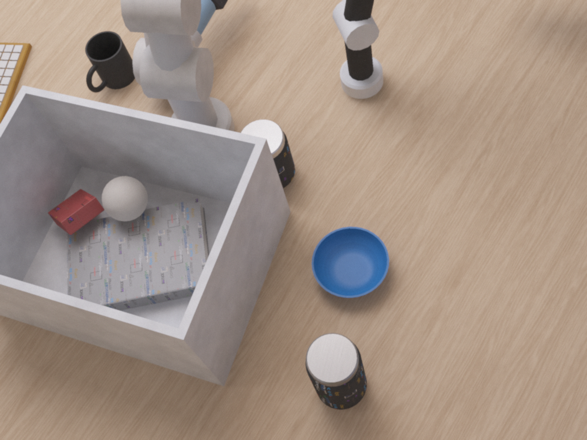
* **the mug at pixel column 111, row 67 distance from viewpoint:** 137.5 centimeters.
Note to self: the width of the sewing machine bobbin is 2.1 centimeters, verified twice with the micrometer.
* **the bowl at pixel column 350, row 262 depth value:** 119.9 centimeters.
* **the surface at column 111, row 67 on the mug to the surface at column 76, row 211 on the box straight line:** 30 centimeters.
